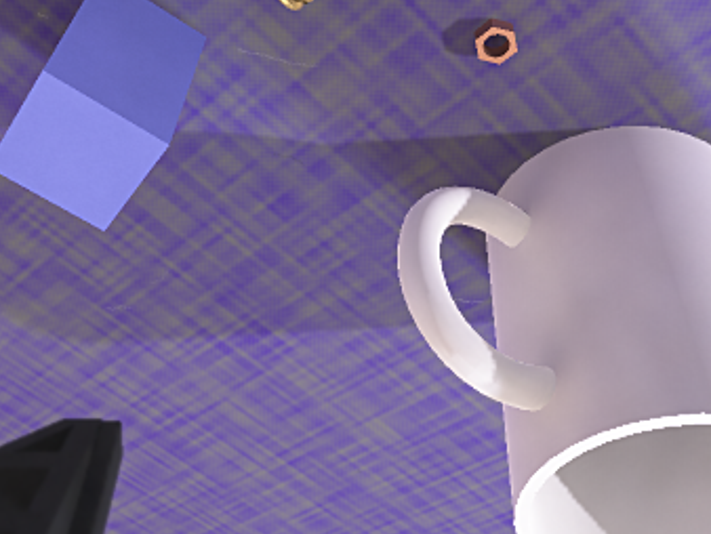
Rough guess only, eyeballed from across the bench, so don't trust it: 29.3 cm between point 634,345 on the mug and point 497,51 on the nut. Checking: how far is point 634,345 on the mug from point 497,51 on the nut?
About 8.5 cm.

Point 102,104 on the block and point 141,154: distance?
About 1.5 cm.

